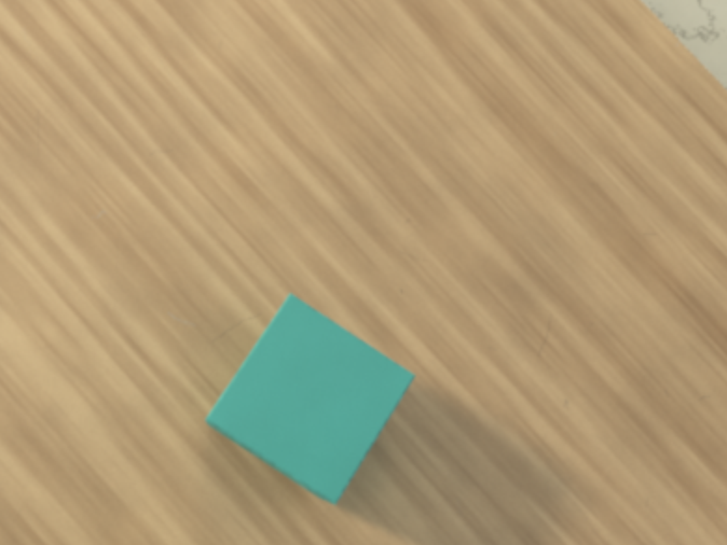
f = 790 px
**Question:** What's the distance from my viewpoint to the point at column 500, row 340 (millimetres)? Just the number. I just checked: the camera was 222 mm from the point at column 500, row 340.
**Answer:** 222

